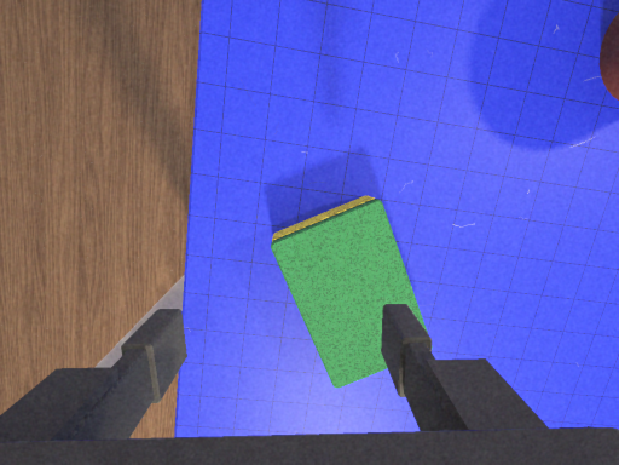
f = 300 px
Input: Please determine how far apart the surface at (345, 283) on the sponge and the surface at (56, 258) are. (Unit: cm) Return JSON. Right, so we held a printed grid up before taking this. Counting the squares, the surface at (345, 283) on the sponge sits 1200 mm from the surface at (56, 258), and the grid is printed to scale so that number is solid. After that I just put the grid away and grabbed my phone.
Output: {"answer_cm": 120}
